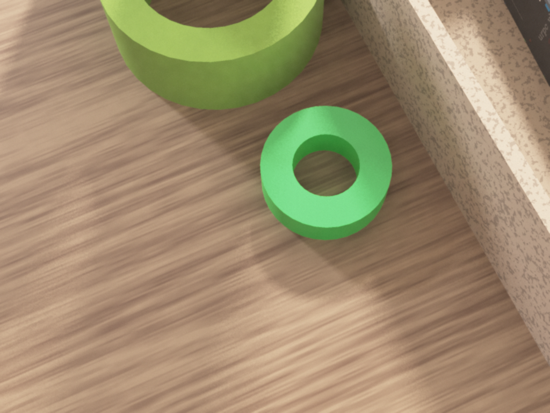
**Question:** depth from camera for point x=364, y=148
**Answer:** about 0.388 meters

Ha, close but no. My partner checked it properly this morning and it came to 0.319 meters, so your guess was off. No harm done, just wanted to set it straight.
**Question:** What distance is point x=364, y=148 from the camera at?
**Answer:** 0.319 meters

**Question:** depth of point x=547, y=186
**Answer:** about 0.326 meters

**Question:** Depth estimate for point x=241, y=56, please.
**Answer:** about 0.307 meters

